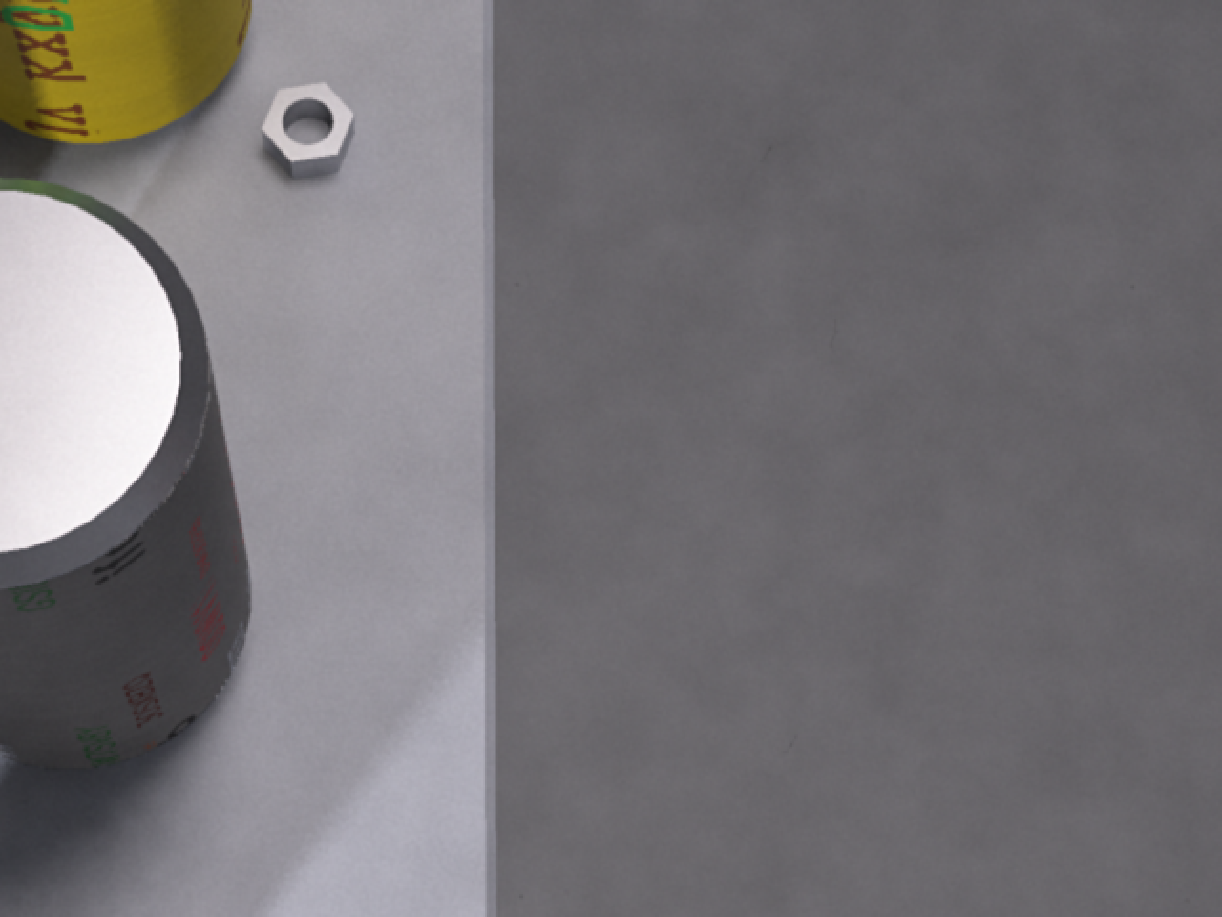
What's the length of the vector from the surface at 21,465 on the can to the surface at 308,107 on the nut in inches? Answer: Straight line: 6.7 in.
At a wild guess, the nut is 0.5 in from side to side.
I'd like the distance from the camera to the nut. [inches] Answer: It's 22 in away.
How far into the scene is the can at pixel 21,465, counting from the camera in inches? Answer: Approximately 16.1 in.
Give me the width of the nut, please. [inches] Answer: I'd put it at 0.7 in.
